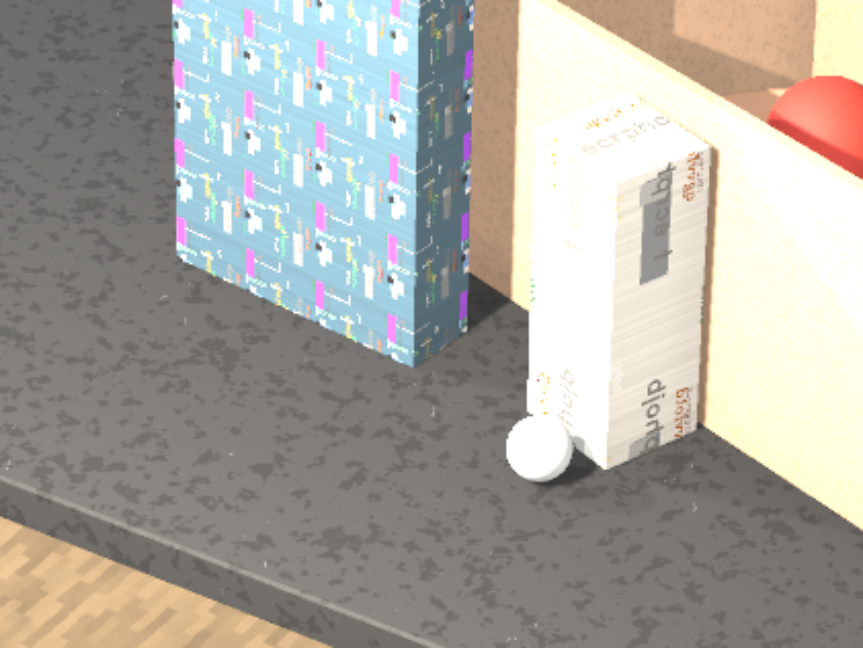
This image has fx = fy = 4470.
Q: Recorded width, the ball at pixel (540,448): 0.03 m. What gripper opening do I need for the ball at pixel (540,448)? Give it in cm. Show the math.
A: Real size ≈ 3.0 cm (your figure)
Answer: 3.0 cm
